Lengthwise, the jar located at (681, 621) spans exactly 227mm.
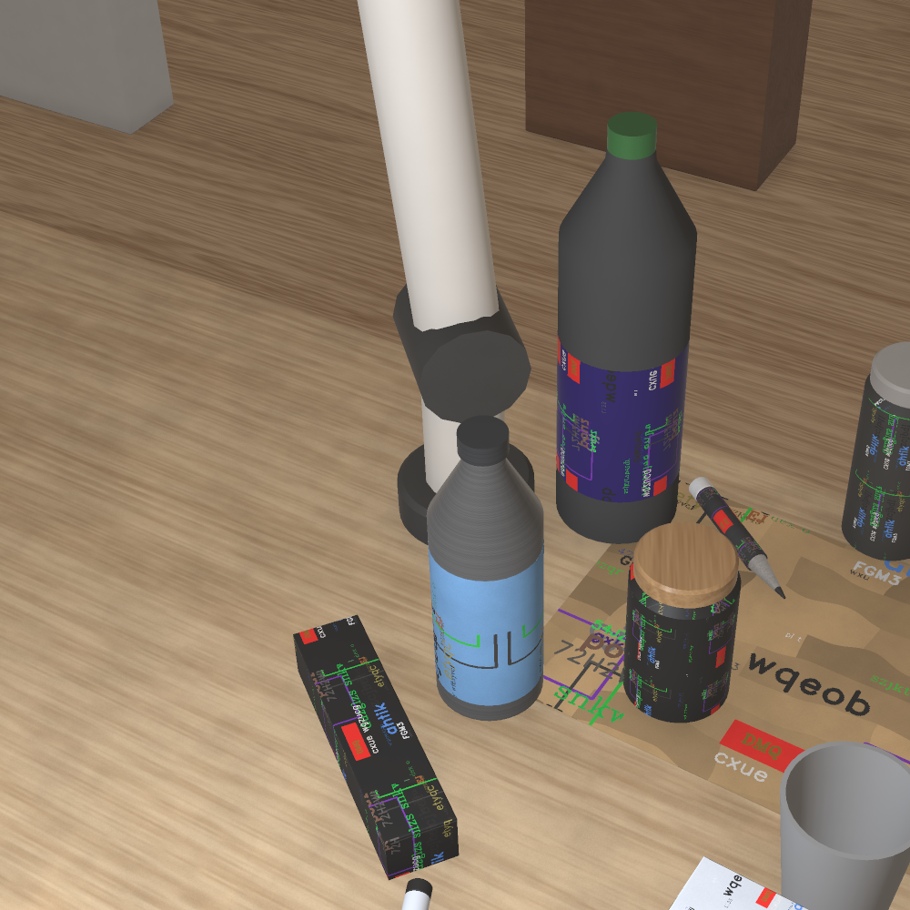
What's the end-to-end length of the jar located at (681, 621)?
227mm
